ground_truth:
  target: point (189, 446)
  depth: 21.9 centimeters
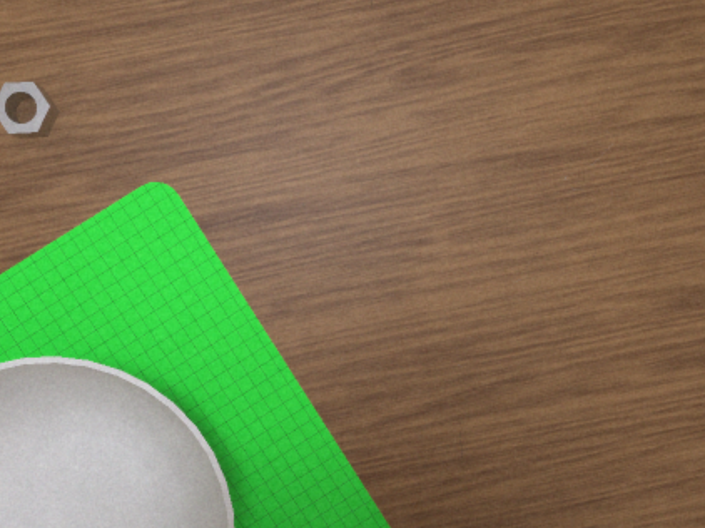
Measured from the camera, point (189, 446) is 21.9 centimeters away.
